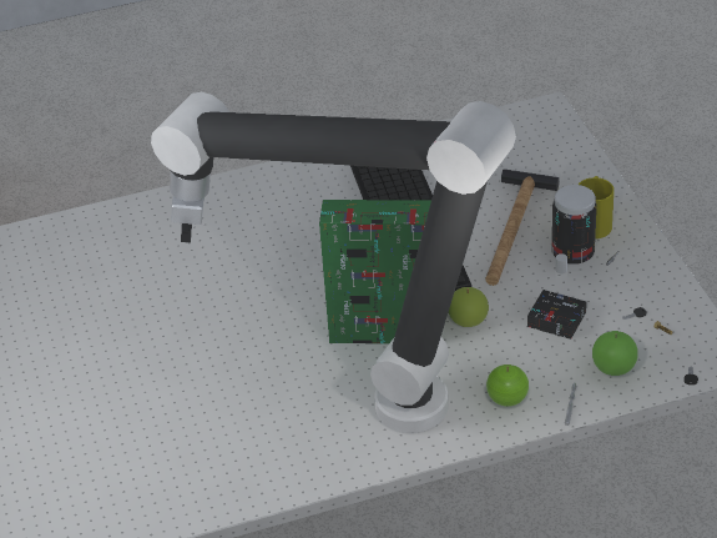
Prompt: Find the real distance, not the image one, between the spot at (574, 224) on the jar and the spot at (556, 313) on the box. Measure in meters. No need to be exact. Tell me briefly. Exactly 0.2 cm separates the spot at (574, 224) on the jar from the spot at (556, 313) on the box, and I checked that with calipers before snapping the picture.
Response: That 0.2 cm doesn't fit this picture. I'd estimate 0.2m.

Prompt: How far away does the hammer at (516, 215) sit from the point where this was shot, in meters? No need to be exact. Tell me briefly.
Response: That's 3.4m.

